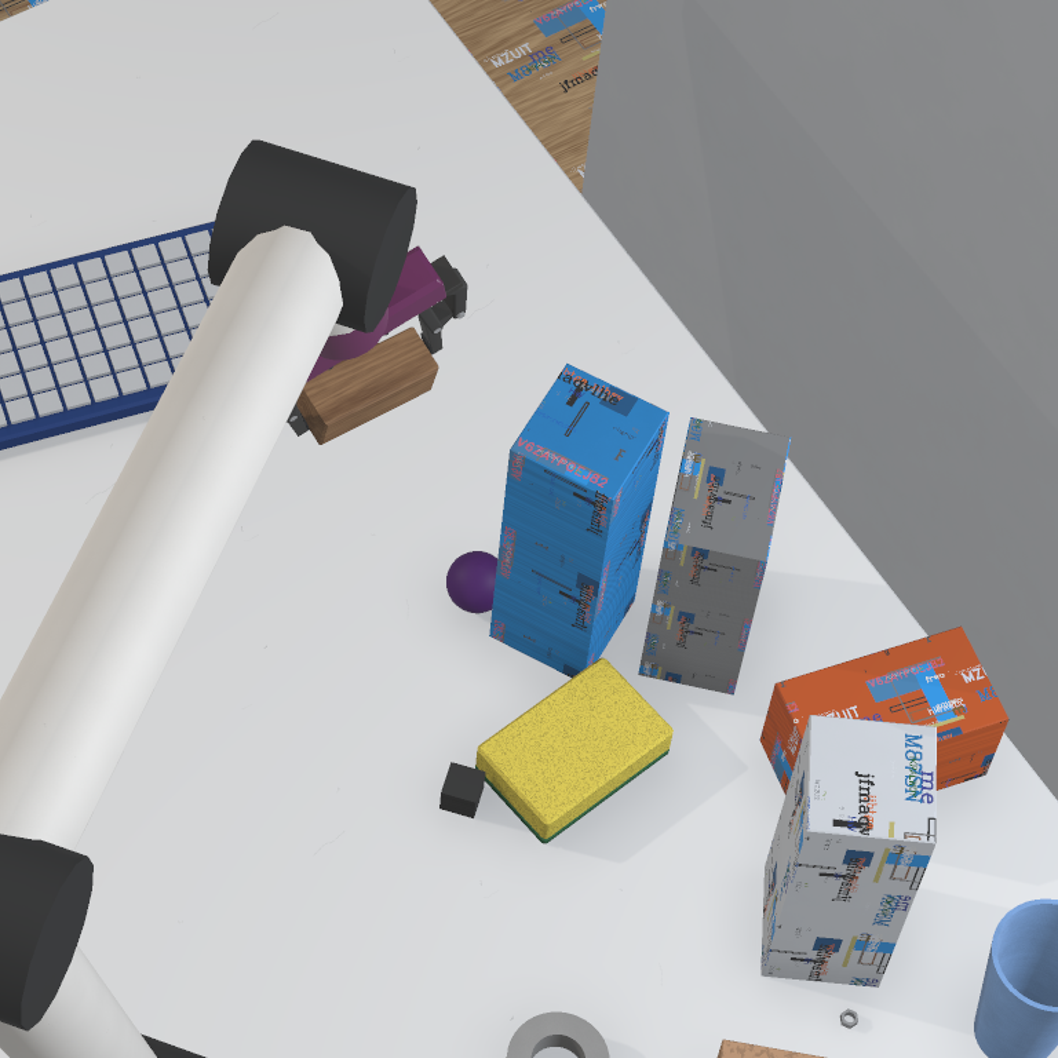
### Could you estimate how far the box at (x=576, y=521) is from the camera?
1.86 m

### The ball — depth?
2 m

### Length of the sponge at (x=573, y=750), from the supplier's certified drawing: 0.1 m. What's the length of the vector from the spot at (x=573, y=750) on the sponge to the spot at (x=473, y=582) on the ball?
0.12 m

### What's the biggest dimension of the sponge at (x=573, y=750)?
0.1 m

